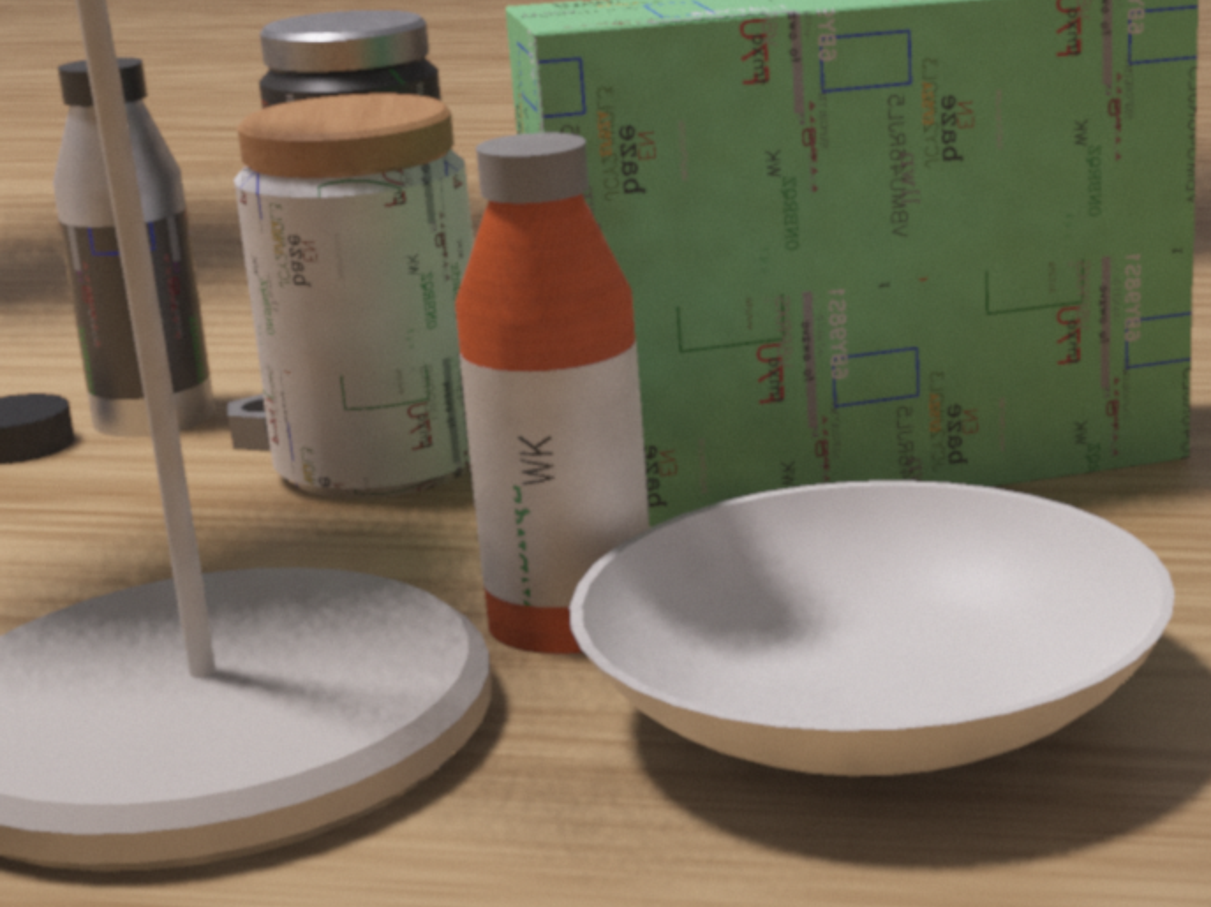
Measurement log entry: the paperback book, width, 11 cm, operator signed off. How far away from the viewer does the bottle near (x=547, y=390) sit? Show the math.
Real size ≈ 4.8 cm
Edge pixels: (466, 400), (638, 386)
Size in the image = √((638 − 466)² + (400 − 386)²) = 173 px
Focal length ≈ 2110 px
Distance from the camera = focal length × real size / size in the image = 2110 × 4.8 / 173 = 58.5 cm
